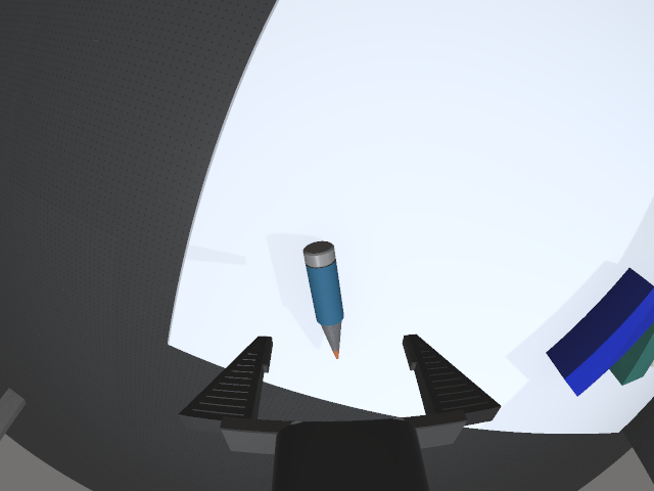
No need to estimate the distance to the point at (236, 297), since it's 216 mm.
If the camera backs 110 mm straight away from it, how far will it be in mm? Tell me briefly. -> That comes to 326 mm.
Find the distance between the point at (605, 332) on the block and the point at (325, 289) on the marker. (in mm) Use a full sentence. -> Between the point at (605, 332) on the block and the point at (325, 289) on the marker, the distance is 256 mm.
